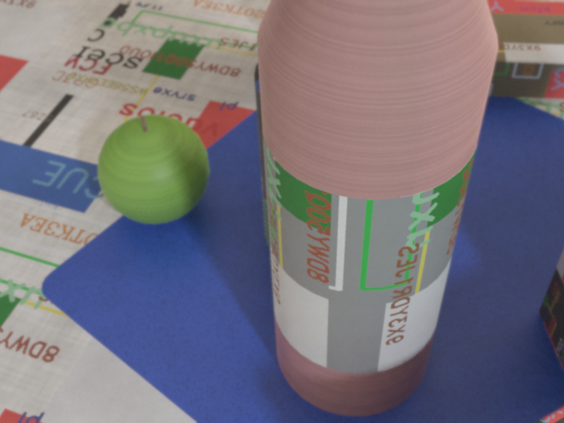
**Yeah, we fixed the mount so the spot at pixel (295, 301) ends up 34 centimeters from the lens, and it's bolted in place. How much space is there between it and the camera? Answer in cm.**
34 cm.

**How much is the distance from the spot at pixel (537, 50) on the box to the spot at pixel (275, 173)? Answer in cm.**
33.7 cm.

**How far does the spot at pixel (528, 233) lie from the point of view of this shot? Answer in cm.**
47.6 cm.

